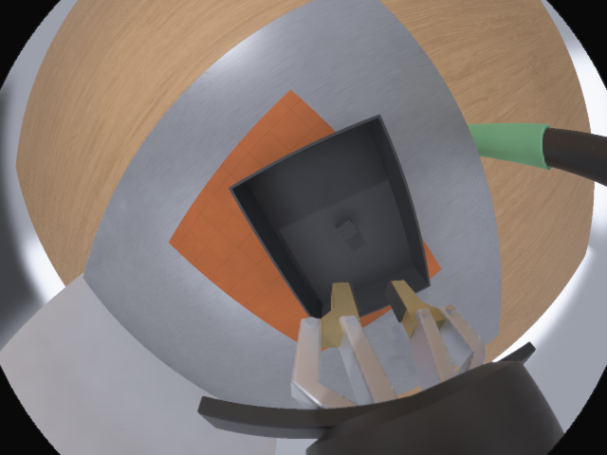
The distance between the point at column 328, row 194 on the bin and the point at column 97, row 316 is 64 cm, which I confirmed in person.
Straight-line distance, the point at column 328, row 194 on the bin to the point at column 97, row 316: 64 cm.
